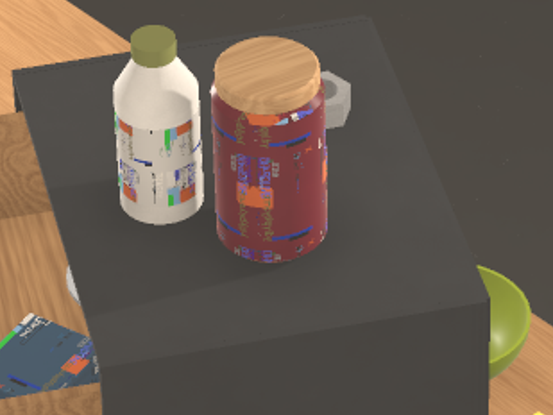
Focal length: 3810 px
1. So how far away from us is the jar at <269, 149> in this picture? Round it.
Estimated at 248 centimetres.
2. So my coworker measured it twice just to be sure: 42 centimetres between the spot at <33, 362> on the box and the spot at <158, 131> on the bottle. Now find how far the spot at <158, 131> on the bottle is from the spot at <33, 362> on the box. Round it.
It's 42 centimetres.
